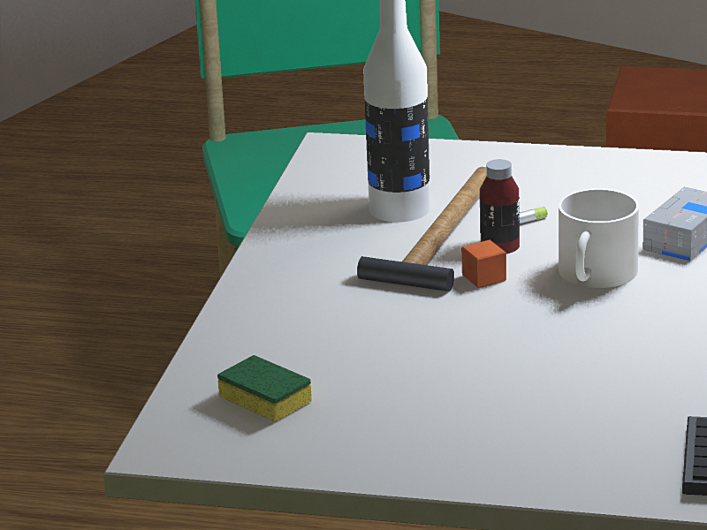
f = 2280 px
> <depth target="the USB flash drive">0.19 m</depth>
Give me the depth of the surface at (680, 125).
4.08 m
